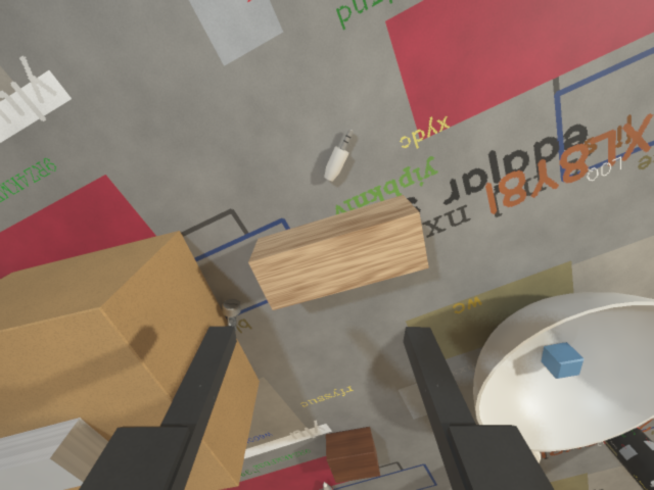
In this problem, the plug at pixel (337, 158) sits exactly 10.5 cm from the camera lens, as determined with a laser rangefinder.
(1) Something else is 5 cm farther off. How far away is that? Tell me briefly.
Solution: It works out to 15.5 cm.
